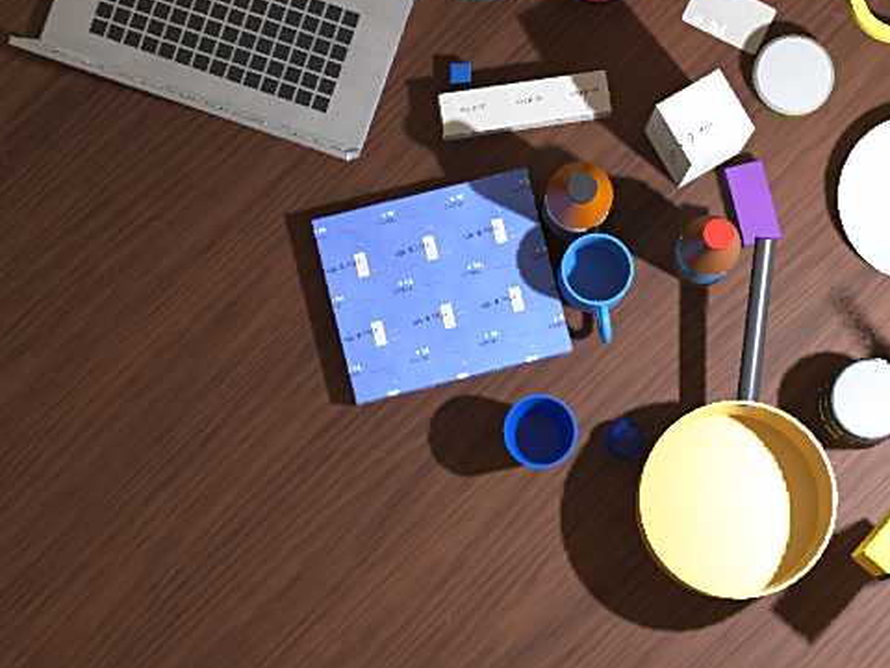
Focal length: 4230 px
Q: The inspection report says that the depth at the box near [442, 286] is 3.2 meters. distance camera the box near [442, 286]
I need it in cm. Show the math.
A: Distance ~ 320.0 cm (as stated)
Answer: 320.0 cm
